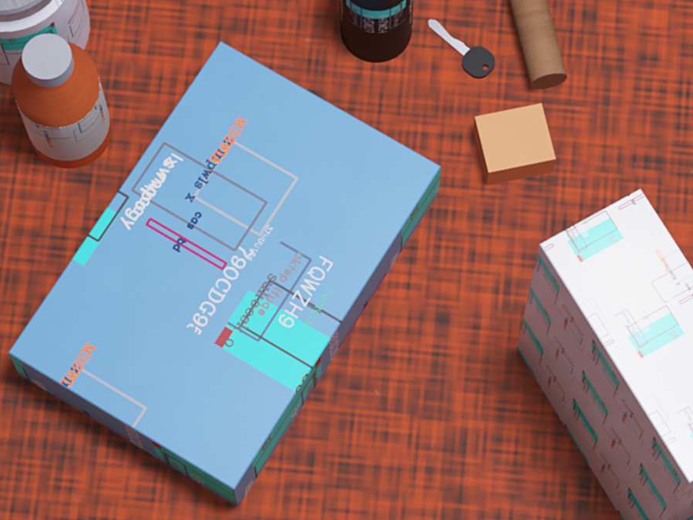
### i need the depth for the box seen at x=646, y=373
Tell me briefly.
I'd estimate 4.2 feet.

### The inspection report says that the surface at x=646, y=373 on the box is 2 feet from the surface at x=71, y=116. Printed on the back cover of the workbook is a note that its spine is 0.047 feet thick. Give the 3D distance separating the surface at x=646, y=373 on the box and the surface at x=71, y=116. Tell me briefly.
It's 2 feet, as stated.

